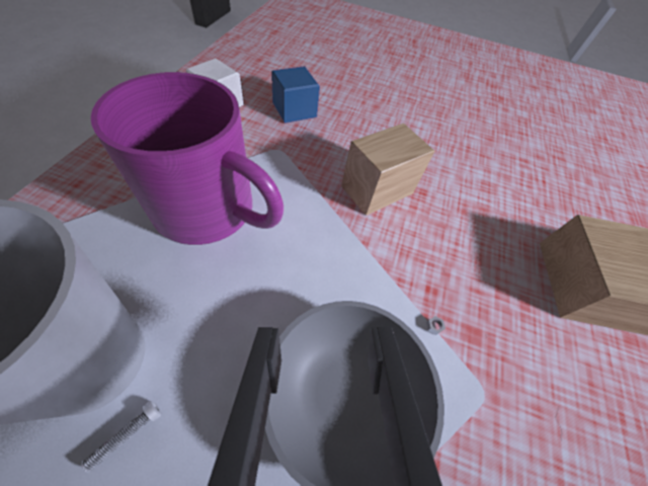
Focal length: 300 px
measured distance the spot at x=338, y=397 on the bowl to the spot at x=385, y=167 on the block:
15 cm.
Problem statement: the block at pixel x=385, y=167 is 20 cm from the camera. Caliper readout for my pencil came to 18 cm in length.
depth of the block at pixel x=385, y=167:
20 cm.
